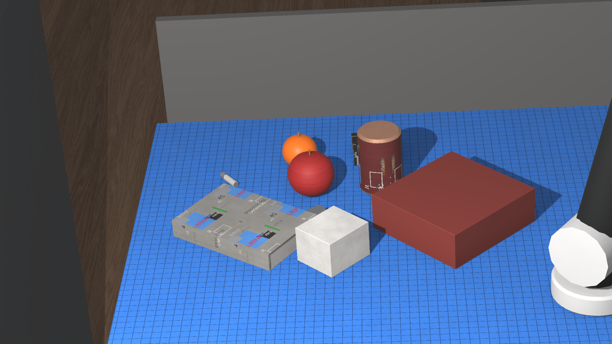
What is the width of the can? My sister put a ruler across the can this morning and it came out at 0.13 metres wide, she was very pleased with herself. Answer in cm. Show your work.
Actual size ≈ 13.0 cm, as given
So the width is 13.0 cm.
